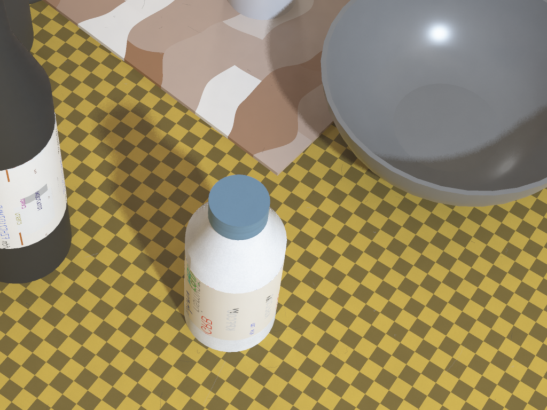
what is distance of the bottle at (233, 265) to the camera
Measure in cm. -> Approximately 59.4 centimeters
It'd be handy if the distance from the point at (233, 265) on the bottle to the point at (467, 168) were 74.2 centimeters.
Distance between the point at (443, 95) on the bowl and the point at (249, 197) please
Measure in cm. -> Approximately 22.8 centimeters
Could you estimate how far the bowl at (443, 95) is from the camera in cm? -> Approximately 76.6 centimeters
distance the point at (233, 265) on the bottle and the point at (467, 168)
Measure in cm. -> Approximately 20.6 centimeters
